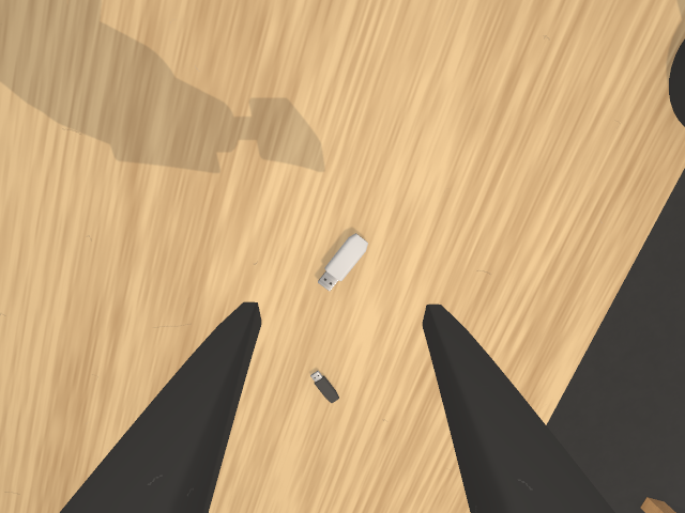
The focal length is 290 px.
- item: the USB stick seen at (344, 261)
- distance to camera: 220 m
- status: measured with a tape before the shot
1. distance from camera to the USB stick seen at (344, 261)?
About 221 millimetres, going by the photo. Is 220 m a typo?
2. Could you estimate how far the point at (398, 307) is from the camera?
about 241 millimetres
